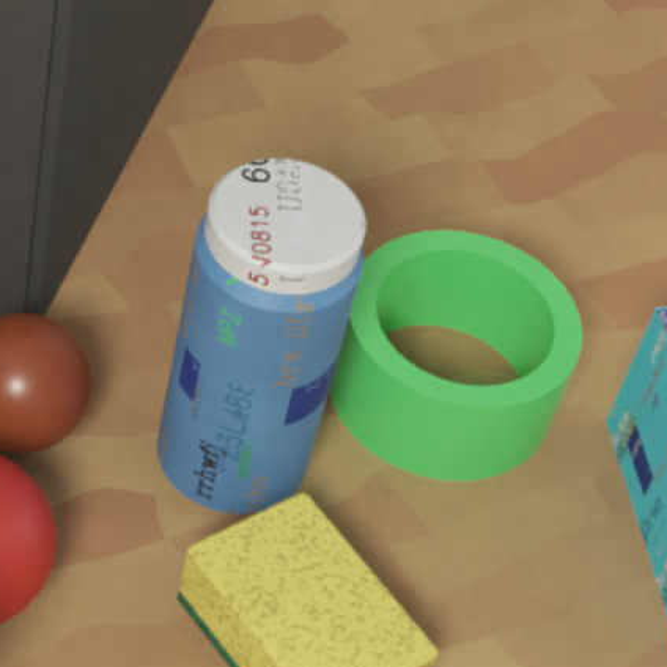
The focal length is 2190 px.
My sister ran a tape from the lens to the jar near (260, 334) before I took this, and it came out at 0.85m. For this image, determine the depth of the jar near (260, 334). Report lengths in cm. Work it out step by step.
Depth = 85.0 cm, as given
So the depth is 85.0 cm.
